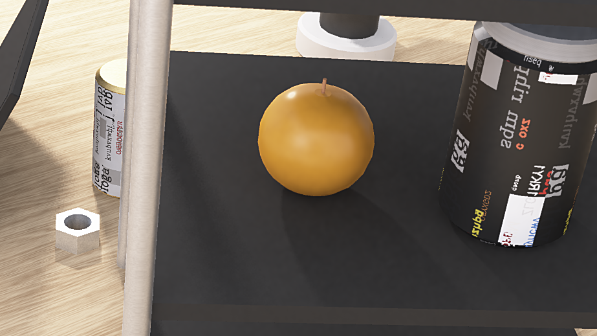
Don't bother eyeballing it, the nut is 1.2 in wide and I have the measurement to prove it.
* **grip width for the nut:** 1.2 in
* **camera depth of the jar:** 22.8 in
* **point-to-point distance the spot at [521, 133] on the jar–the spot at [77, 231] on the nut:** 15 in
